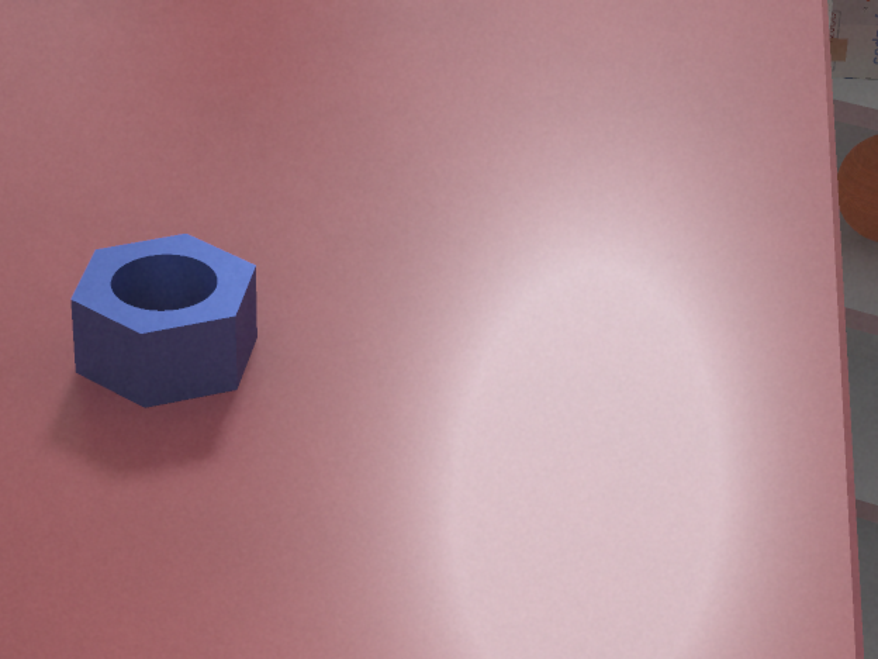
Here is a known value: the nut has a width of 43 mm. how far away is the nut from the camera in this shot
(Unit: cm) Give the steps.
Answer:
Physical size = 4.3 cm (your figure)
Edges: (73, 326), (256, 315)
Apparent size = √((256 - 73)² + (326 - 315)²) = 183 px
Focal length ≈ 2760 px
Distance from the camera = focal length × physical size / apparent size = 2760 × 4.3 / 183 = 64.9 cm
